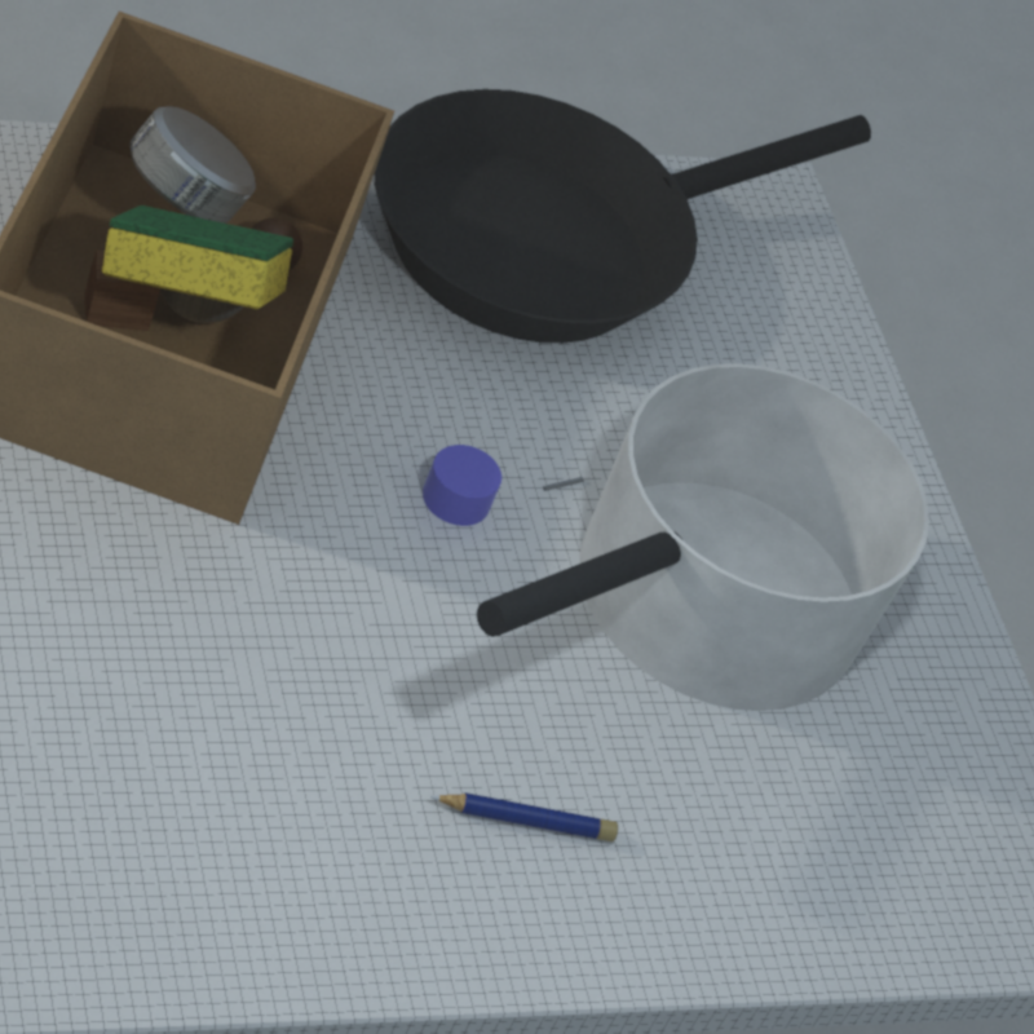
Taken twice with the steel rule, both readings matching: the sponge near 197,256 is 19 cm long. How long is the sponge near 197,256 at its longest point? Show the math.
Actual span = 19.0 cm (from the question)
No estimate is needed, so the answer is 19.0 cm.
